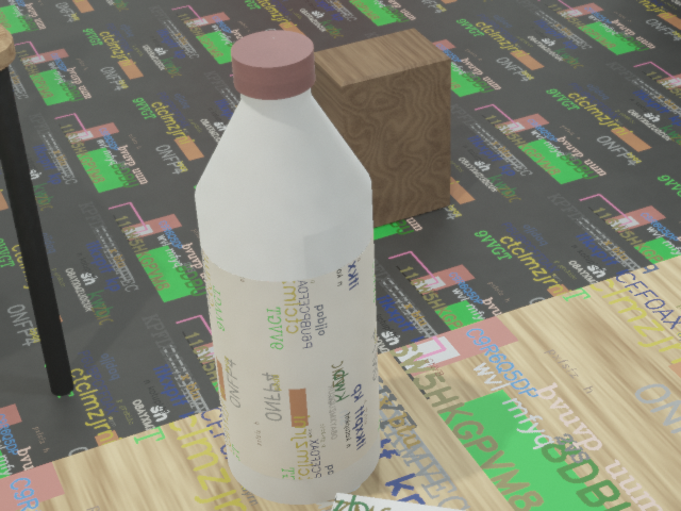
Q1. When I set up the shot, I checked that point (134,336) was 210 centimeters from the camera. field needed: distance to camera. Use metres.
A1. 2.1 m

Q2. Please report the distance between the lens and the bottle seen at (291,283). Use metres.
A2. around 0.621 m

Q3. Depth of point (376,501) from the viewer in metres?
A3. around 0.607 m

